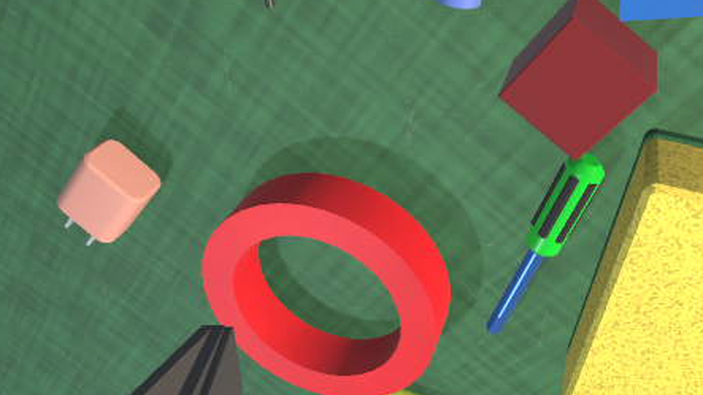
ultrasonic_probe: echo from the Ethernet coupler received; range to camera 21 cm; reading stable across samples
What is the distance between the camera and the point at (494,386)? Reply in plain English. Relative to the camera, the point at (494,386) sits at a depth of 30.1 cm.
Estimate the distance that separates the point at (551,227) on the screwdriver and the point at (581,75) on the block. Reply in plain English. The Euclidean distance from the point at (551,227) on the screwdriver to the point at (581,75) on the block measures 6.5 cm.
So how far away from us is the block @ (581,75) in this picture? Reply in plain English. The range from the camera to the block @ (581,75) is 18.3 cm.
